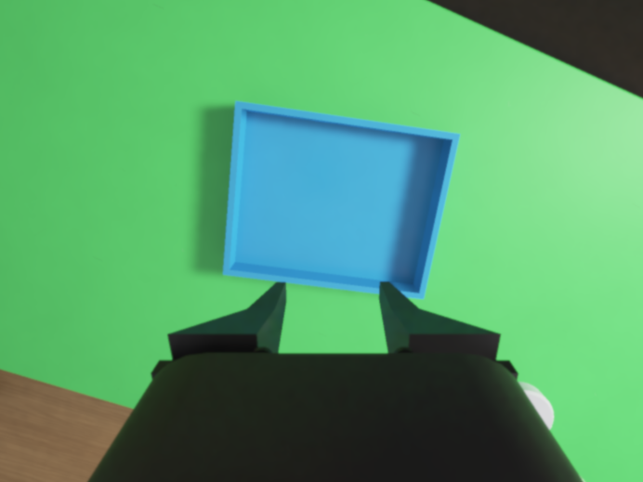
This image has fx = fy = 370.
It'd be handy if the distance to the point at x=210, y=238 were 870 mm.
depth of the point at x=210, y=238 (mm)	416
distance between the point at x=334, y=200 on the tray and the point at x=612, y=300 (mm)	353
